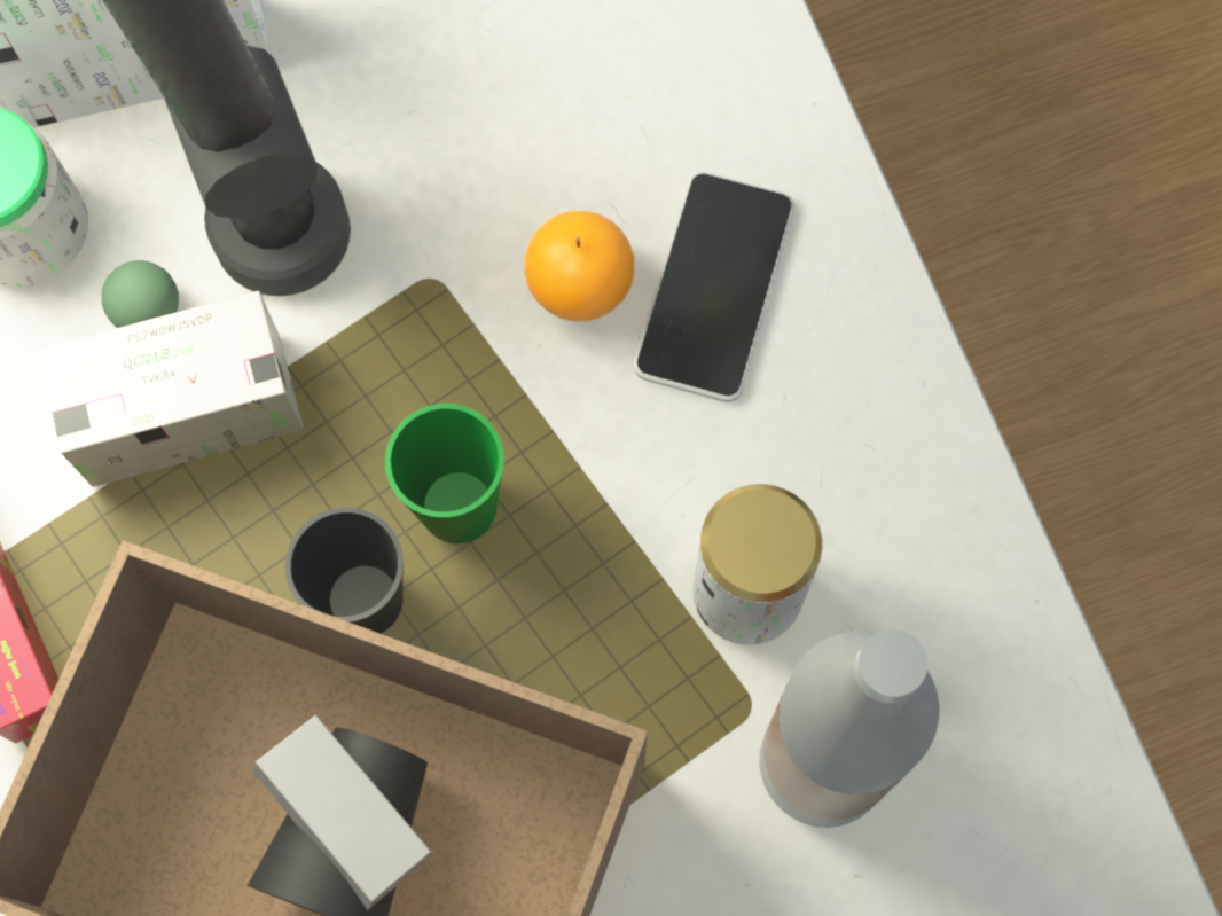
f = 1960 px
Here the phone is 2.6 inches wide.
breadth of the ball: 1.6 inches.
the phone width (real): 2.6 inches.
